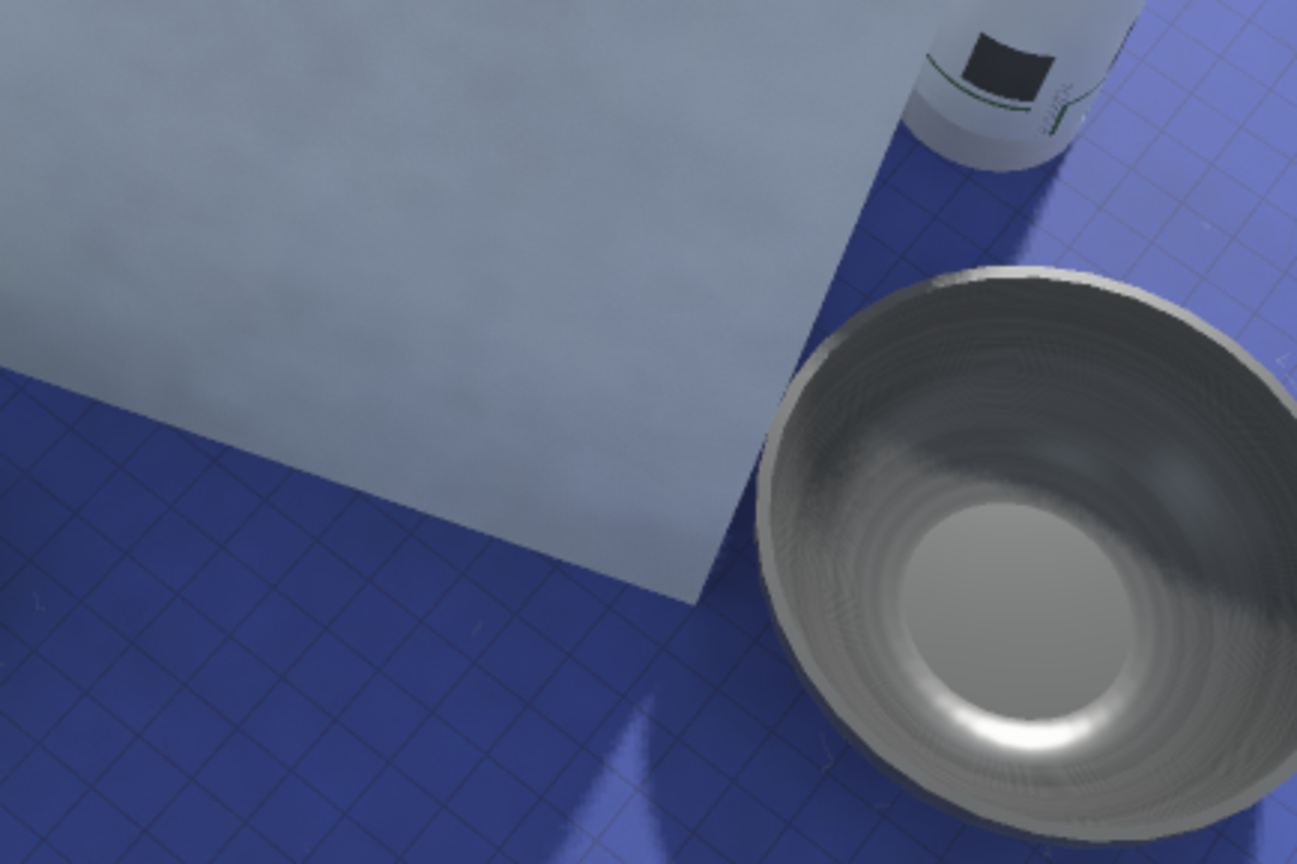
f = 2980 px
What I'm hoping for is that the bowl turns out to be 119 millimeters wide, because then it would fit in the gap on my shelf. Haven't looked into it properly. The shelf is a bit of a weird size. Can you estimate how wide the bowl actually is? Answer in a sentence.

It measures about 136 millimeters.

